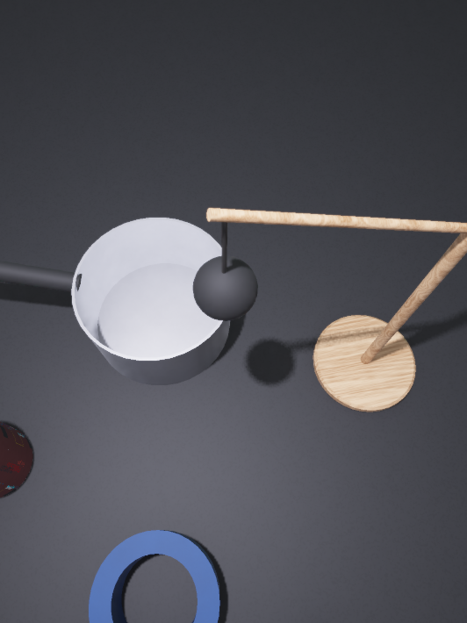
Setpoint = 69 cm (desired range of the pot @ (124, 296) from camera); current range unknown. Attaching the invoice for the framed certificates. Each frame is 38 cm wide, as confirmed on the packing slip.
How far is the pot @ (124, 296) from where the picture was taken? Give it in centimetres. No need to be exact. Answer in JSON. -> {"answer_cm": 58}
